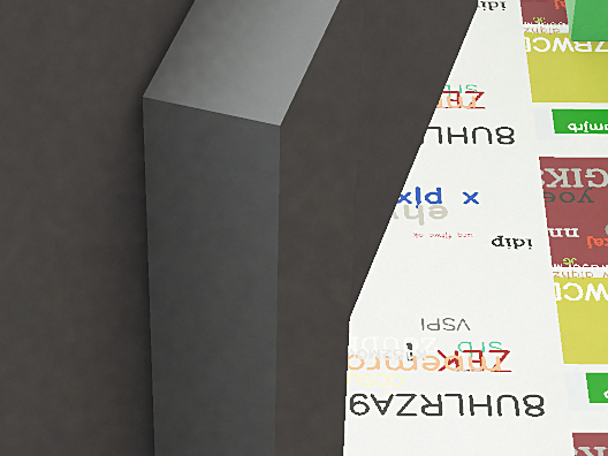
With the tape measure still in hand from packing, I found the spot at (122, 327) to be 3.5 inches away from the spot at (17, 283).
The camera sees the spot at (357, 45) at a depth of 24.4 inches.
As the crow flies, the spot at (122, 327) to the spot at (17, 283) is 3.5 inches.
